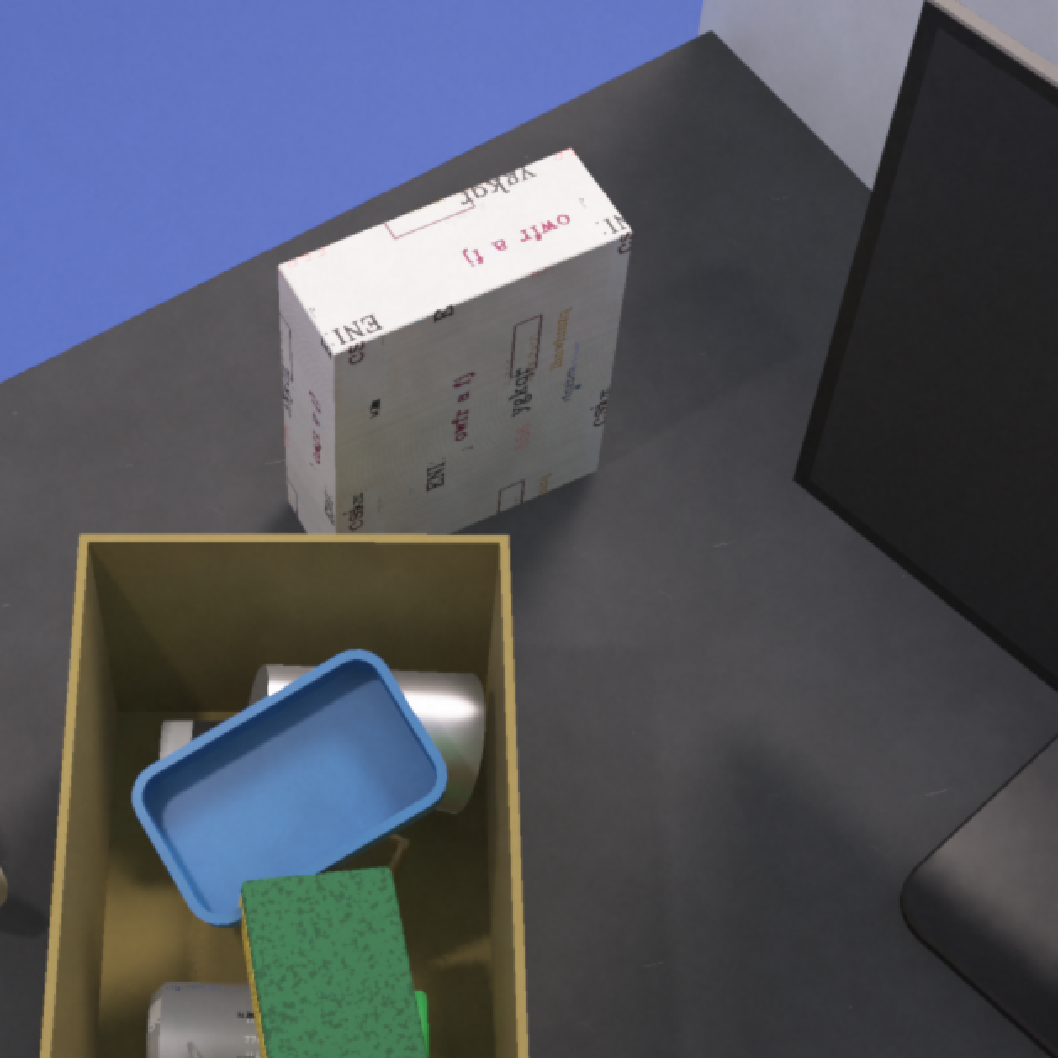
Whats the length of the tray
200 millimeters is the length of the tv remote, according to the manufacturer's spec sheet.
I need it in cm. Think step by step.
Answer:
Depth ≈ 110.0 cm
Opposite edges: (165, 863), (415, 715)
Span in the image = √((415 − 165)² + (863 − 715)²) = 291 px
Focal length ≈ 2410 px
Physical span = depth × span in the image ÷ focal length = 110.0 × 291 ÷ 2410 = 13.3 cm
